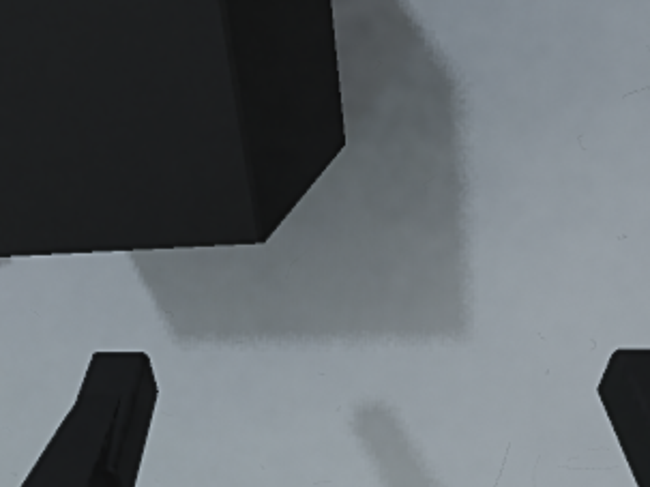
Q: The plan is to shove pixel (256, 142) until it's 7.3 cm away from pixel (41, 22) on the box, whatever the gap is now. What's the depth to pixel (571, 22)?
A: 16.9 cm
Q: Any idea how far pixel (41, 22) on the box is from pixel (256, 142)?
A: 3.8 cm
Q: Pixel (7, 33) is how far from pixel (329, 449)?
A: 17.4 cm
